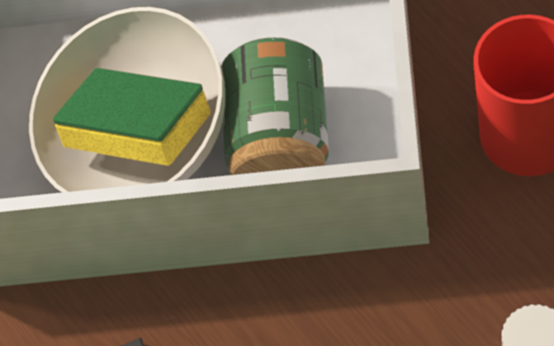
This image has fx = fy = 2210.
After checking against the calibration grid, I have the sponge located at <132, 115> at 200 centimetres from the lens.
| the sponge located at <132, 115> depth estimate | 200 centimetres |
